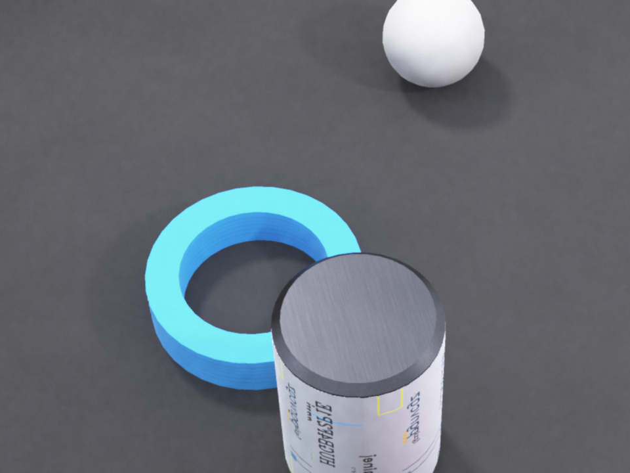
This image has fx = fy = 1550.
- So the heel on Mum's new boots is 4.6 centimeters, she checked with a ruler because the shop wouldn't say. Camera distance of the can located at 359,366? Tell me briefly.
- Estimated at 64.1 centimeters.
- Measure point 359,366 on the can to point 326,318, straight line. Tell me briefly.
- Looks like 2.8 centimeters.
